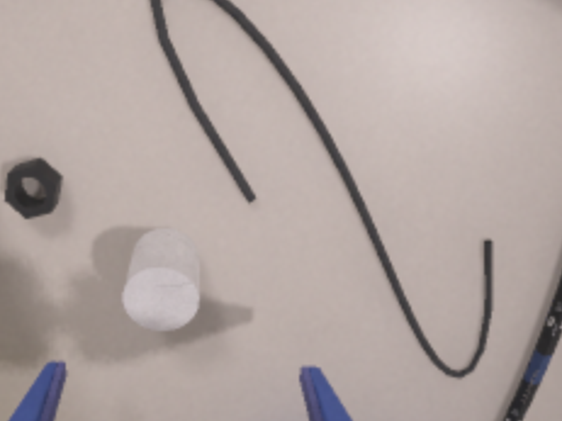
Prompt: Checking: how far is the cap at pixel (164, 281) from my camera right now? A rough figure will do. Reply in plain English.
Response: Estimated at 15cm.

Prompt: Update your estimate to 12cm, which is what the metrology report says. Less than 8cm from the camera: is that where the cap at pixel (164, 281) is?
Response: no

